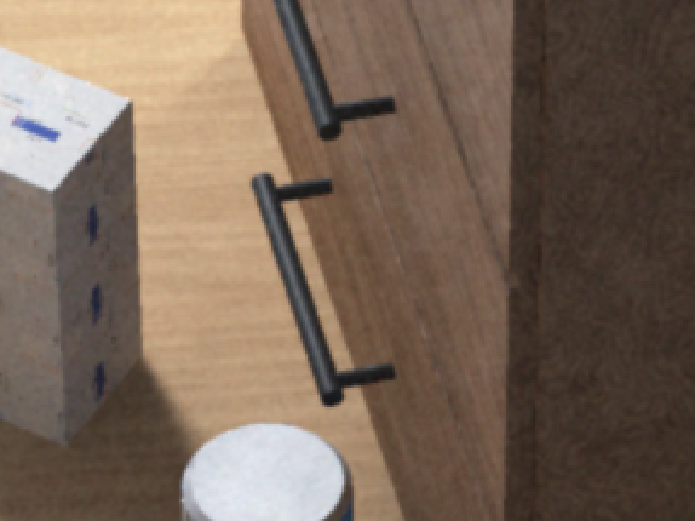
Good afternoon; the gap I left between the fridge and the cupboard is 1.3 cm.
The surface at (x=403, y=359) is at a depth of 284 cm.
